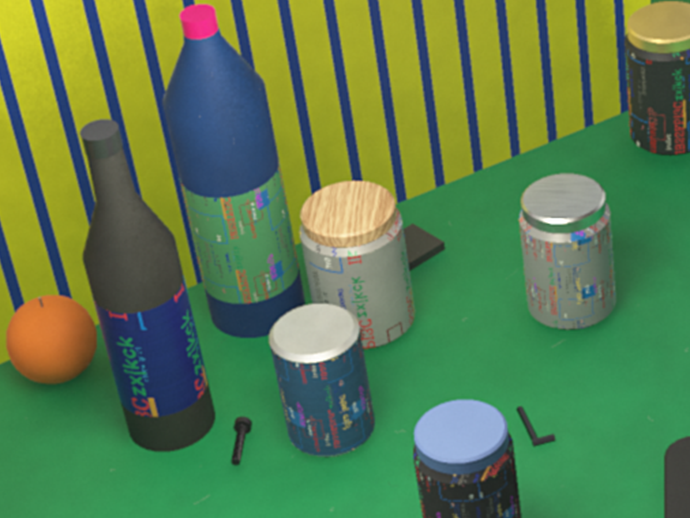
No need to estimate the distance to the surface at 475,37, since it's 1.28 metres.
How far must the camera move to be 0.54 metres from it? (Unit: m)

0.74 metres.

